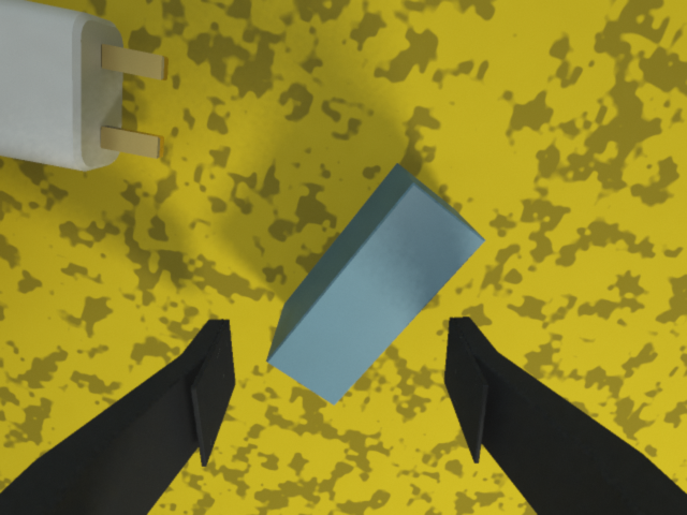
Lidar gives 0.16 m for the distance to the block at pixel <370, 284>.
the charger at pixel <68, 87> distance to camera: 0.156 m
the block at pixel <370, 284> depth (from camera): 0.16 m
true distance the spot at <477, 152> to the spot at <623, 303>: 0.106 m
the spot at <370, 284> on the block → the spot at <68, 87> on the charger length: 0.127 m
